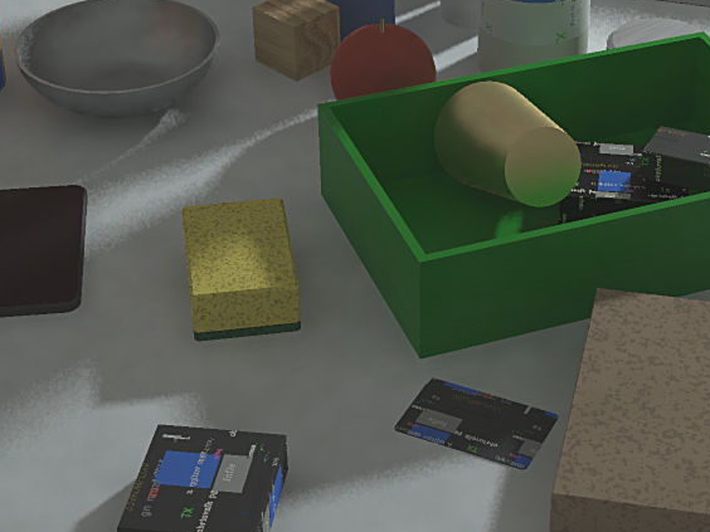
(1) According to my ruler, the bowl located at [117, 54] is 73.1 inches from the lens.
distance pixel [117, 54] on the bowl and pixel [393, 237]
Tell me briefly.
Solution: 20.5 inches
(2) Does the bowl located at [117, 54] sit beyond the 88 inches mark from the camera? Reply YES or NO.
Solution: NO
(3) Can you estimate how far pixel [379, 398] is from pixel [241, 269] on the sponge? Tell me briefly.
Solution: 6.5 inches
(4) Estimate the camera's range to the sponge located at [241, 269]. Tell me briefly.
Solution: That's 58.5 inches.
